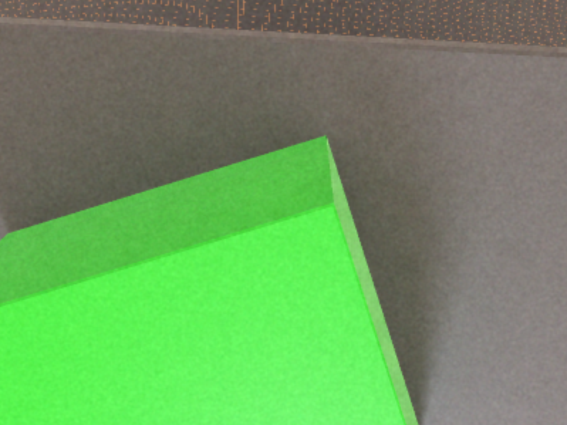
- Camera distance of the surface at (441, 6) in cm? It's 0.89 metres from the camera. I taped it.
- 89 cm
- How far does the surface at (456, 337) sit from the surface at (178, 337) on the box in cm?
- 12.3 cm
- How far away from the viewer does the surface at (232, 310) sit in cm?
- 17.5 cm
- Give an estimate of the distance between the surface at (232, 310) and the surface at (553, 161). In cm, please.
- 12.9 cm
